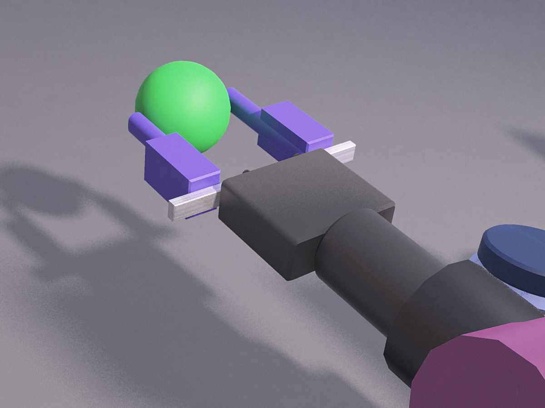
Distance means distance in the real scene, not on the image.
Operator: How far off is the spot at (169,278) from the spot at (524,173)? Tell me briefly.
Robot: About 20.5 inches.
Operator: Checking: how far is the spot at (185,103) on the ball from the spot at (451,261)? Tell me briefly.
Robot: Around 12.1 inches, point to point.
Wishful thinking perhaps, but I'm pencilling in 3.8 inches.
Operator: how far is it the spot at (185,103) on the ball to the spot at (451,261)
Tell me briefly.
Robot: Close to 12.1 inches.
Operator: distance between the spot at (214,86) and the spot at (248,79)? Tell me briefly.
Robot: Looks like 23.7 inches.
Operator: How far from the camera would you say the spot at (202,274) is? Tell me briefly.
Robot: 25.2 inches from the camera.
